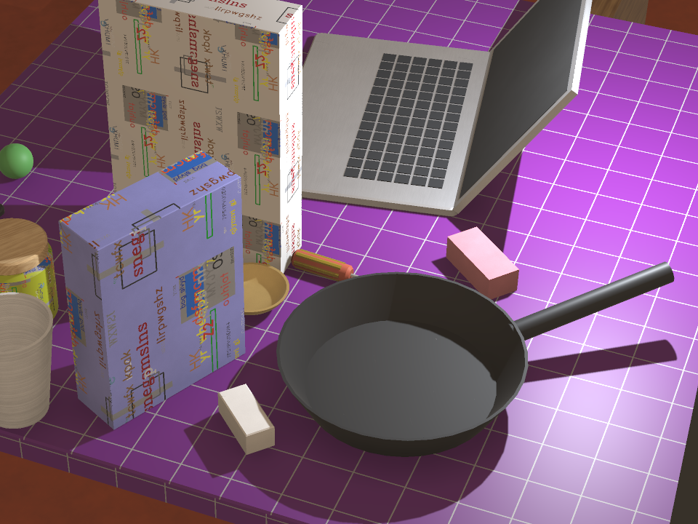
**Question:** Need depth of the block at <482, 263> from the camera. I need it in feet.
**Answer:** Approx. 5.7ft.

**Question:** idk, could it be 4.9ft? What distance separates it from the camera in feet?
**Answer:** Approx. 5.7ft.

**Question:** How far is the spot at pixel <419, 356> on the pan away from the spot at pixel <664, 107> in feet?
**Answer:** Approx. 1.8ft.

